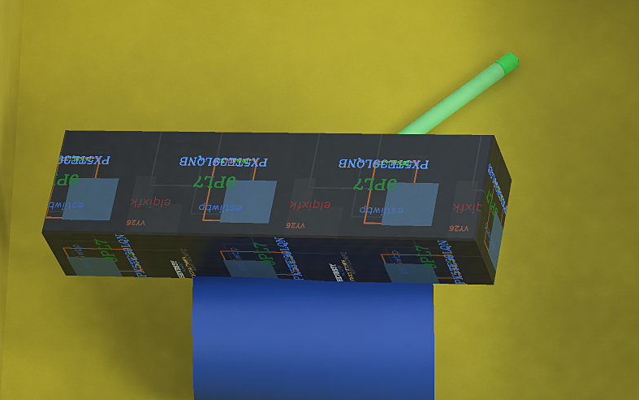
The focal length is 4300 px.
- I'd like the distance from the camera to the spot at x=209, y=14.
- Depth: 194cm.
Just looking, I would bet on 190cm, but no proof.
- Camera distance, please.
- The depth is 194cm.
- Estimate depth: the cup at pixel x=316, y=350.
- It's roughly 172cm from the lens.
